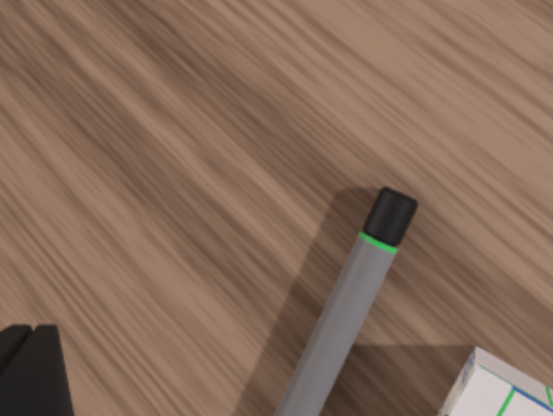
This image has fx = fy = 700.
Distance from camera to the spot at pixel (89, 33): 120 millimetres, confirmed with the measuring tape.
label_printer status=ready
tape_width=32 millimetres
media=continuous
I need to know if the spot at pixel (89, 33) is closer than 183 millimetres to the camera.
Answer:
yes
